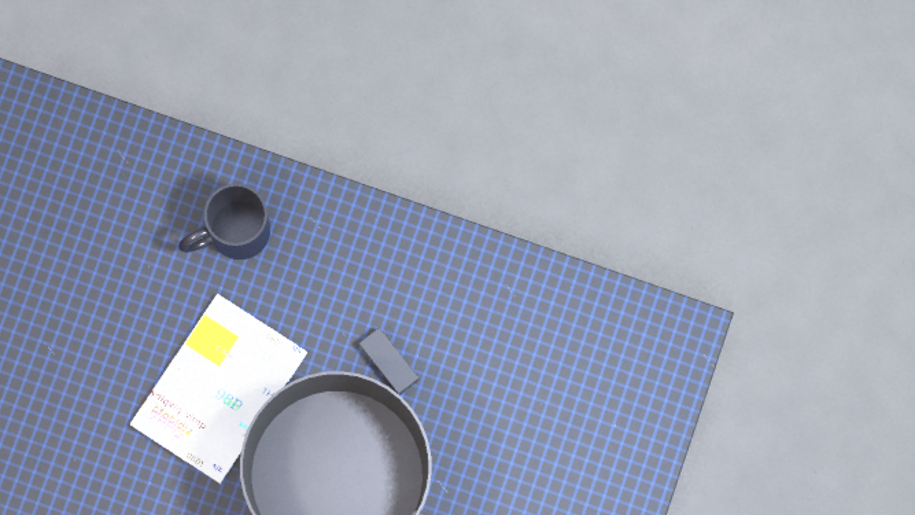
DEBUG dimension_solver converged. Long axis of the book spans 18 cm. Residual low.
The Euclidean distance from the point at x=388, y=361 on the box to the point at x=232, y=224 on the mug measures 25 cm.
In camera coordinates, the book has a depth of 214 cm.
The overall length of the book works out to 18 cm.
